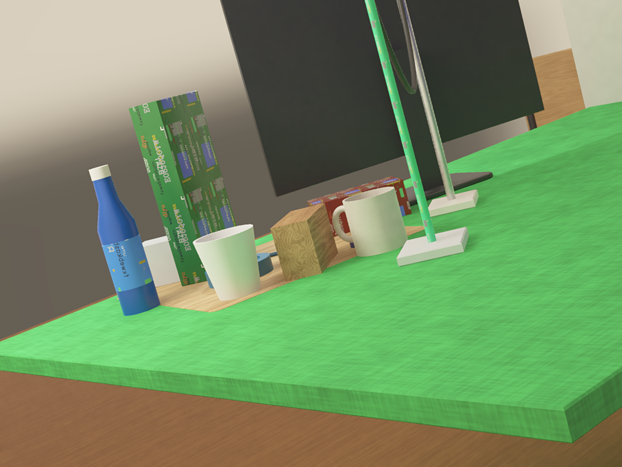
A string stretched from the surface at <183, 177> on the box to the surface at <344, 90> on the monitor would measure 39.6cm.
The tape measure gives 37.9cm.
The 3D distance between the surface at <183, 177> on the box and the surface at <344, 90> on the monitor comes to 37.9cm.
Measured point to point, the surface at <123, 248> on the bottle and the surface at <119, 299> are 8.2cm apart.
